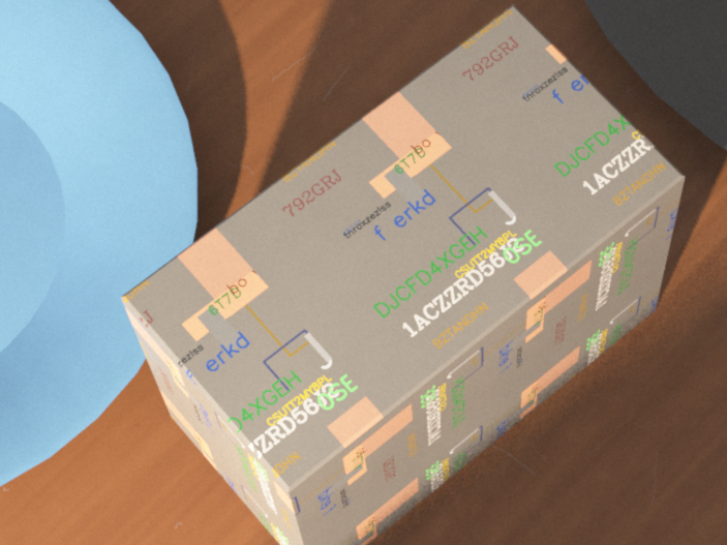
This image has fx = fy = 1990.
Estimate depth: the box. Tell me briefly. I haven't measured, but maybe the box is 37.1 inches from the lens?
About 18 inches from the camera.
